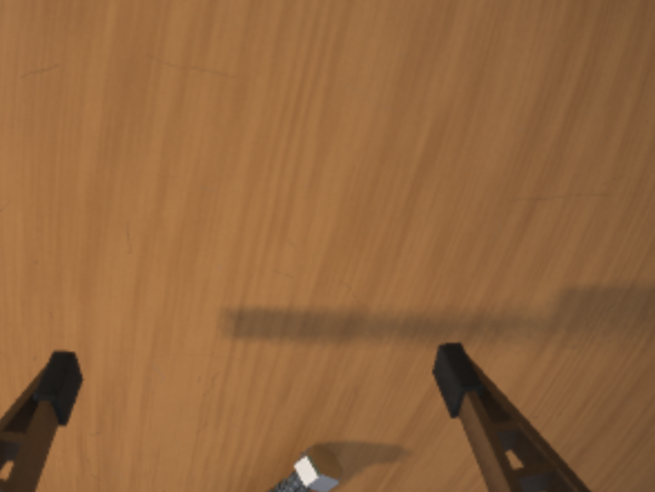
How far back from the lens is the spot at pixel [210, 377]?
approximately 157 mm
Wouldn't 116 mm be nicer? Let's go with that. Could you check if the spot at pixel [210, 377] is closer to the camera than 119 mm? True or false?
false
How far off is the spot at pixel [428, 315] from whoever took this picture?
approximately 157 mm
